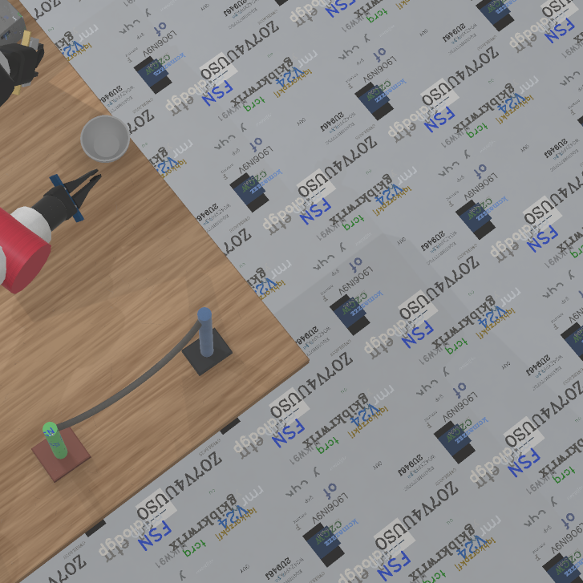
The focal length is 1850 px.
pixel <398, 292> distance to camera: 4.09 metres
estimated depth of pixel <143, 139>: 4.17 metres
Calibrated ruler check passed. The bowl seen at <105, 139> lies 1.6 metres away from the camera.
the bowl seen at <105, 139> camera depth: 1.6 metres
